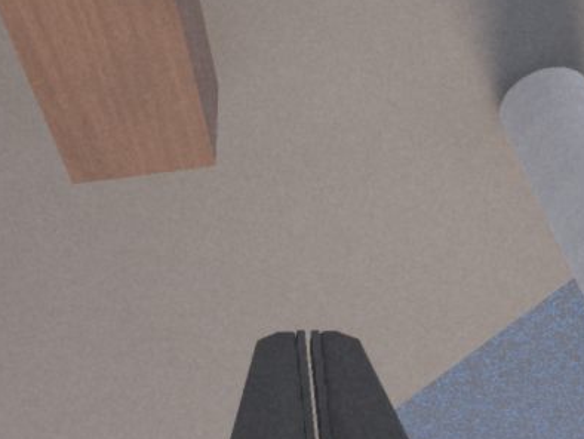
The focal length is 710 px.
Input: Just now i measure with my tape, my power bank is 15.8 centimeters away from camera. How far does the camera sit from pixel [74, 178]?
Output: 15.9 centimeters
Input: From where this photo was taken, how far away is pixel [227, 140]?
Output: 19.5 centimeters
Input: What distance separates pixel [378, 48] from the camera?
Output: 17.8 centimeters
